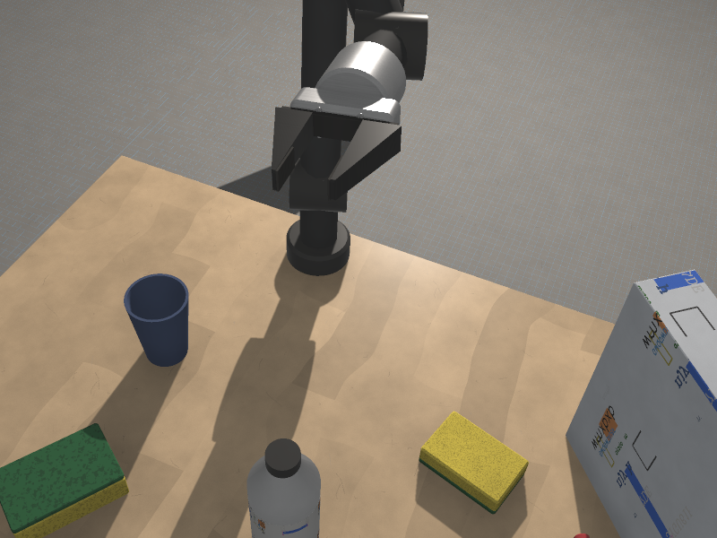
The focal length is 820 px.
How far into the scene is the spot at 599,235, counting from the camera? 2175 mm.
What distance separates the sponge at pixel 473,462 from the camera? 835 mm.
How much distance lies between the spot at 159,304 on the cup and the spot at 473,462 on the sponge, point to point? 384 mm.
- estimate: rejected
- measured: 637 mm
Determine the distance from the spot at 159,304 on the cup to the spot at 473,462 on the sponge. 637 mm.
